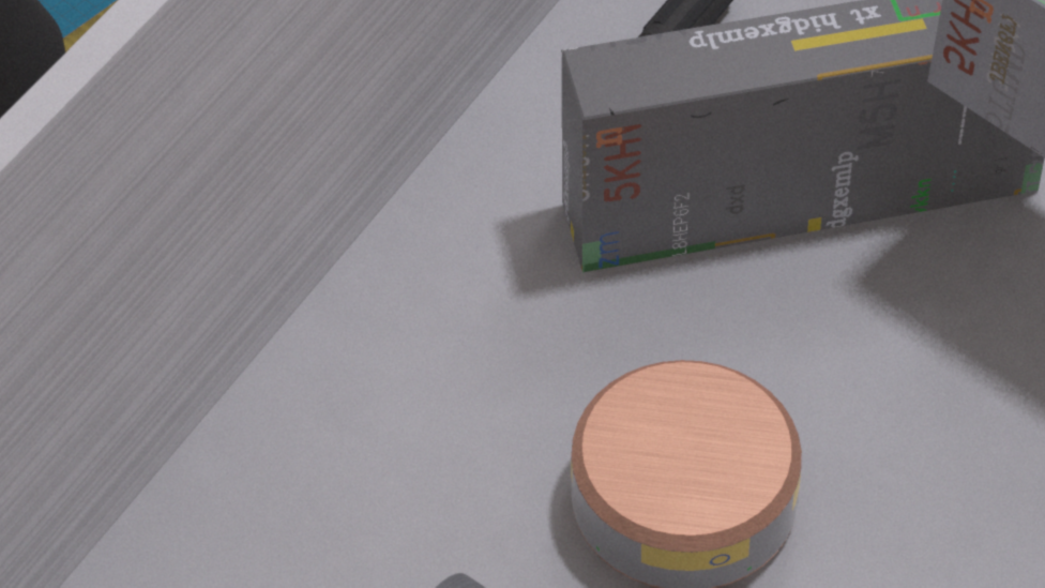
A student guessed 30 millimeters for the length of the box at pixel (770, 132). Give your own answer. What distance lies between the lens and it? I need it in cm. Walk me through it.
Actual size: about 15.3 cm
Opposite edges: (562, 163), (946, 94)
Size in the image = sqrt((946 - 562)^2 + (163 - 94)^2) = 390 px
Focal length: about 2850 px
Distance = focal length * actual size / size in the image = 2850 * 15.3 / 390 = 111.8 cm
